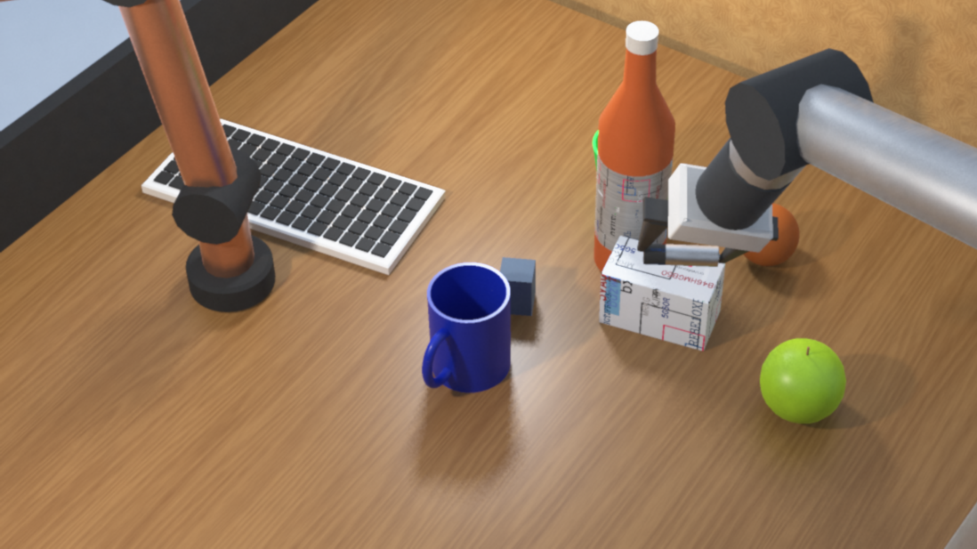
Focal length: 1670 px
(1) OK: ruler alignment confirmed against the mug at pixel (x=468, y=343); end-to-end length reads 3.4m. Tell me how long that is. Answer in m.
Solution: It looks closer to 0.13m, so I'd double-check that 3.4m.
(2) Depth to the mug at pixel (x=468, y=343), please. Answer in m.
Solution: about 1.58m
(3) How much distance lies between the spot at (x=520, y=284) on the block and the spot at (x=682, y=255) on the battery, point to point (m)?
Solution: about 0.28m
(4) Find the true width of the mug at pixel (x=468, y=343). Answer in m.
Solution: about 0.08m
